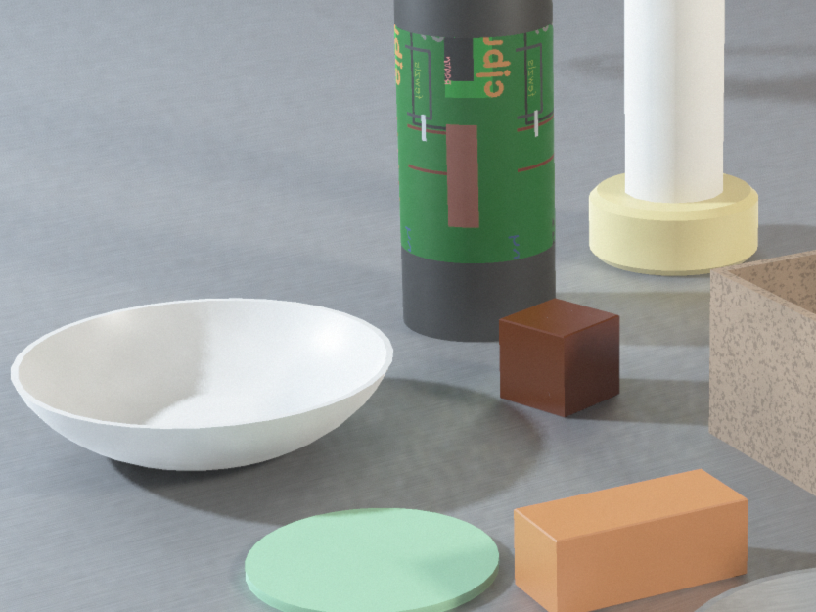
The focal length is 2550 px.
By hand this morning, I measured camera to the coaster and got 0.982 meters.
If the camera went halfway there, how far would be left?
0.491 meters.

